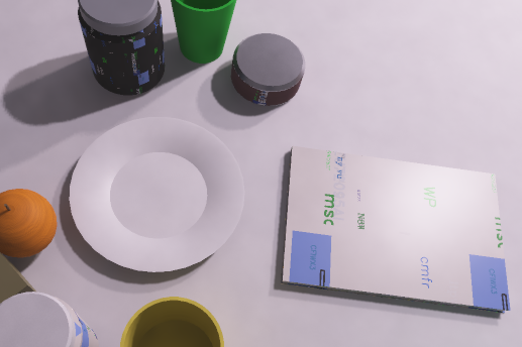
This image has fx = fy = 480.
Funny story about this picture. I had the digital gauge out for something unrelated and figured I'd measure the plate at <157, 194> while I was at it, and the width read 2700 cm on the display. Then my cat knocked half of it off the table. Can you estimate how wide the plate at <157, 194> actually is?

Roughly 18 cm. The 2700 cm figure must have the wrong number or unit.

